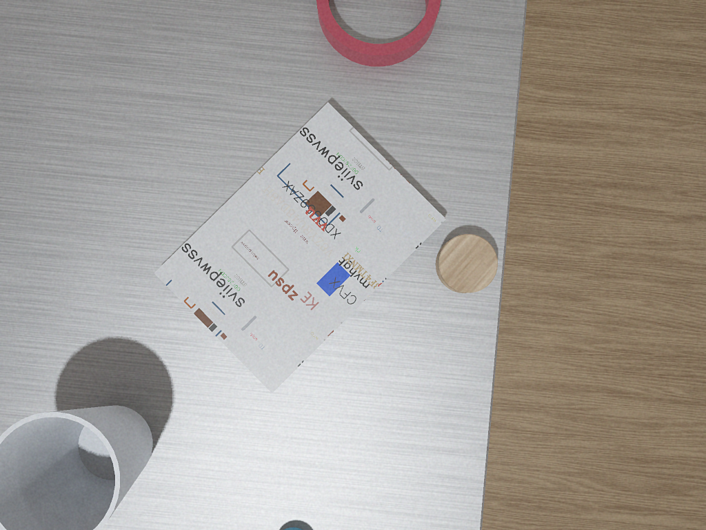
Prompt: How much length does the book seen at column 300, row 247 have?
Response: 7.1 inches

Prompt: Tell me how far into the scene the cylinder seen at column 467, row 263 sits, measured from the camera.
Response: 19.5 inches

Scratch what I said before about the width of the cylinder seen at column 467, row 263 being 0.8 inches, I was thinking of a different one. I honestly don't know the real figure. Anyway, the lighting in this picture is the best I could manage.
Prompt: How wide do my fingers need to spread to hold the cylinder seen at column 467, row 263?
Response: 1.8 inches

